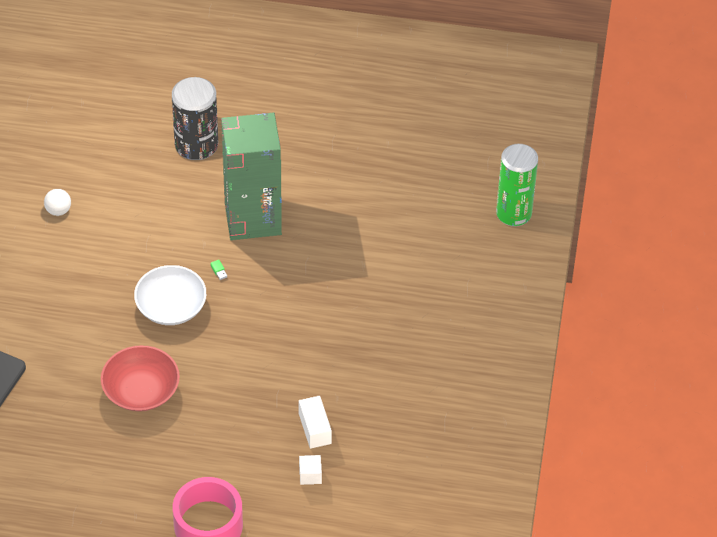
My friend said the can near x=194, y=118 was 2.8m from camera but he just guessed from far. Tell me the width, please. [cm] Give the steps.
Depth: about 371.8 cm
Endpoints: (173, 119), (216, 117)
Span in the image = sqrt((216 - 173)^2 + (119 - 117)^2) = 43 px
Focal length: about 2510 px
Physical span = depth * span in the image / focal length = 371.8 * 43 / 2510 = 6.4 cm
